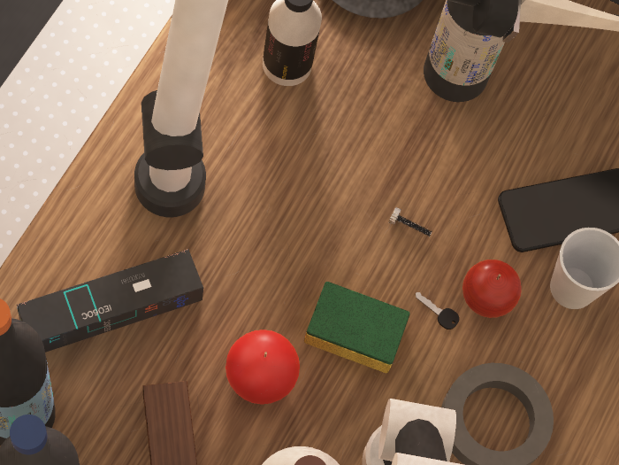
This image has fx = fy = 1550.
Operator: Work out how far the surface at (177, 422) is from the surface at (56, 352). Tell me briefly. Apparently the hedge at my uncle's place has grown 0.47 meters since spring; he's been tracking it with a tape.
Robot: Looks like 0.15 meters.
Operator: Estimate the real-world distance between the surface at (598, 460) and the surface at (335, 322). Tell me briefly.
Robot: Looks like 0.31 meters.
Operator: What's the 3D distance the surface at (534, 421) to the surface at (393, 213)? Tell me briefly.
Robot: Straight line: 0.27 meters.
